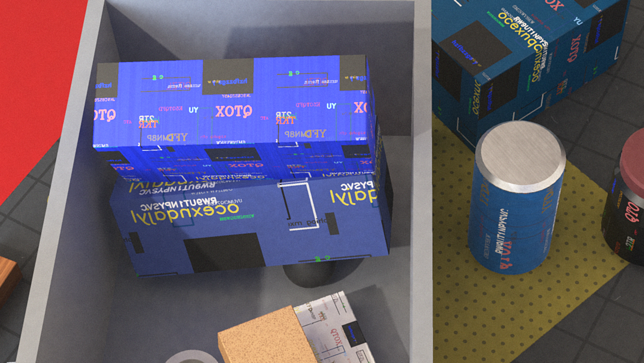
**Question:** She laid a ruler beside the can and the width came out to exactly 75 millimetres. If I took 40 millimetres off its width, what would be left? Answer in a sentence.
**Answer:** Going by the figure you gave, it's 35 millimetres.

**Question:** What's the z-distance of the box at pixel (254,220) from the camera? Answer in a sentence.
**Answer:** The scene depth at the box at pixel (254,220) is 1121 millimetres.

